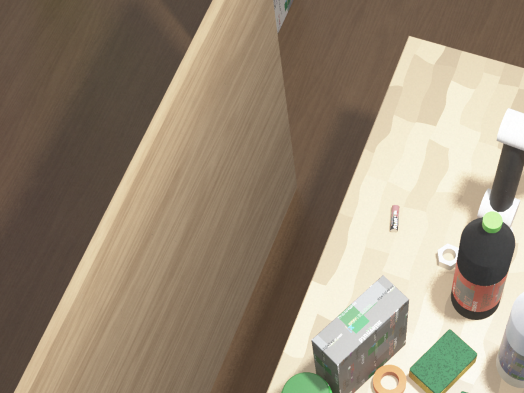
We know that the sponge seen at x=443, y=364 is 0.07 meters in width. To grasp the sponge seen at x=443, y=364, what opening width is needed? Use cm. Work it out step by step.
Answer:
Real size = 7.0 cm (as stated)
No estimate is needed, so the answer is 7.0 cm.
